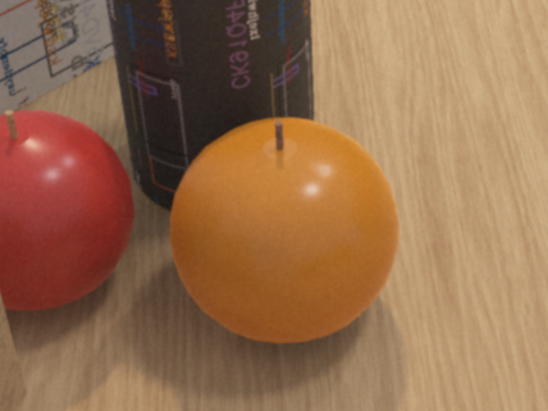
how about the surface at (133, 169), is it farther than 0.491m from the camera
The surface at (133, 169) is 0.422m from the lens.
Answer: no
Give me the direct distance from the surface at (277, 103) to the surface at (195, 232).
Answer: 0.06m
